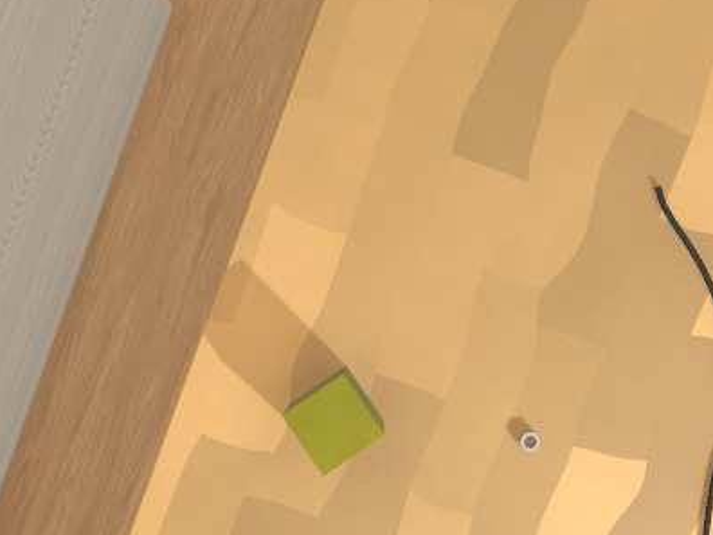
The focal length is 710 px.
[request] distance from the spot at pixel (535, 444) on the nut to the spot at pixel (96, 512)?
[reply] 87.8 cm
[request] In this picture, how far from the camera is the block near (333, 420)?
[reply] 32.5 cm
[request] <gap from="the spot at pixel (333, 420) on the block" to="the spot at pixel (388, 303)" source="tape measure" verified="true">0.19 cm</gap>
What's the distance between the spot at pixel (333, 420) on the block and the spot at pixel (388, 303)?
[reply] That 0.19 cm doesn't fit this picture. I'd estimate 6.8 cm.
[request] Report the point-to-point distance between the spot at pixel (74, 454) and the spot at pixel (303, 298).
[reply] 82.6 cm
